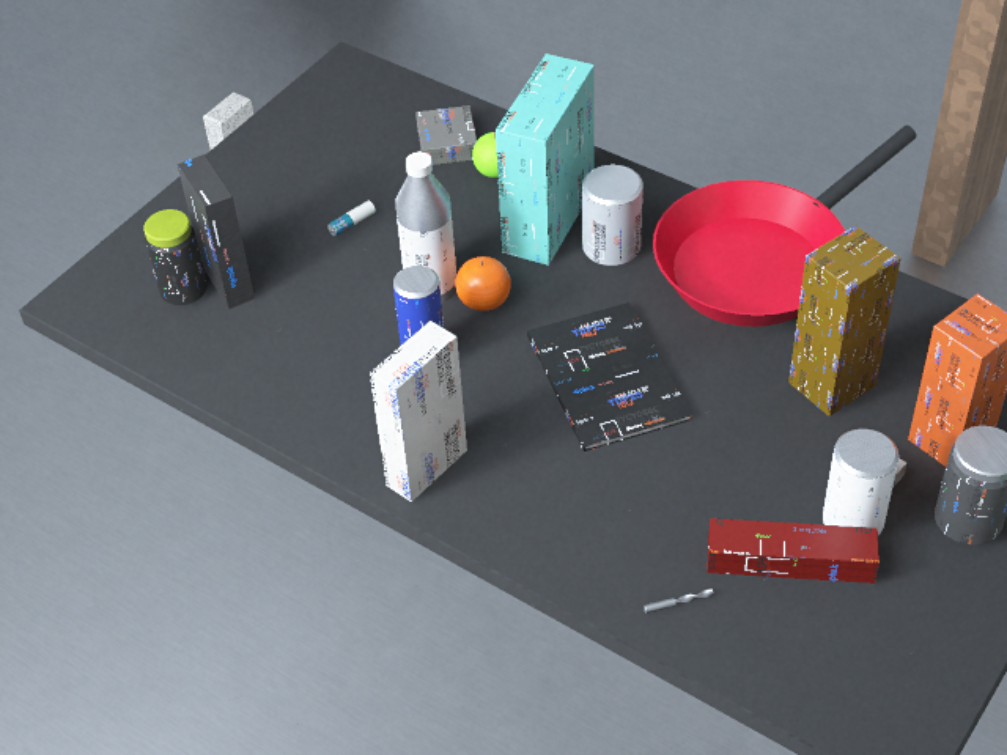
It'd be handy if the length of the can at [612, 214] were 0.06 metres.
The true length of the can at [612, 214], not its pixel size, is 0.12 metres.
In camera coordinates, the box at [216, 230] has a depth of 1.94 metres.
